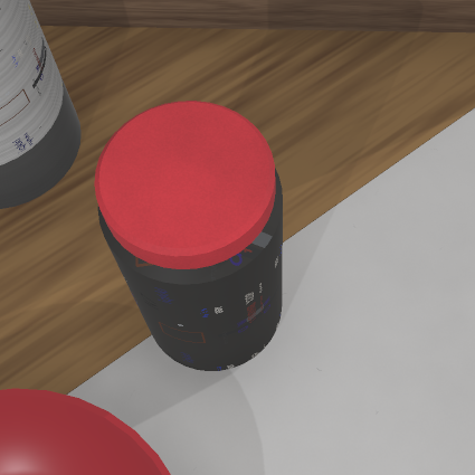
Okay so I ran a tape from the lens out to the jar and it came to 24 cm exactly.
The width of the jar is 6.1 cm.
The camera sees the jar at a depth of 24 cm.
